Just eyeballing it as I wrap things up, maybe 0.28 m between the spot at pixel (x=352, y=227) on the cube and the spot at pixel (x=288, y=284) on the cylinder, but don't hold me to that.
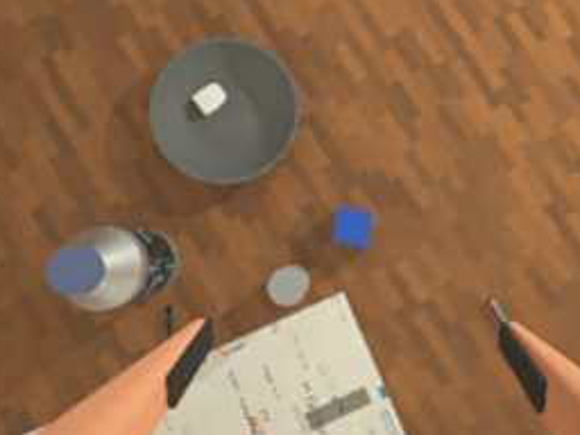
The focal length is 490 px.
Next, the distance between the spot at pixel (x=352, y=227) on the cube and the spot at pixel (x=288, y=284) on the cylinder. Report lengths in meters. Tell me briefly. About 0.071 m, straight-line.
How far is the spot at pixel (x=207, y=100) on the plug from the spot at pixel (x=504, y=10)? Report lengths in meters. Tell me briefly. The distance is about 0.285 m.
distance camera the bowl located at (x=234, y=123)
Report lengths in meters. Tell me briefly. 0.445 m or so.
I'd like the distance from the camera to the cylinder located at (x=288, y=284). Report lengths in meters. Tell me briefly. About 0.381 m from the camera.
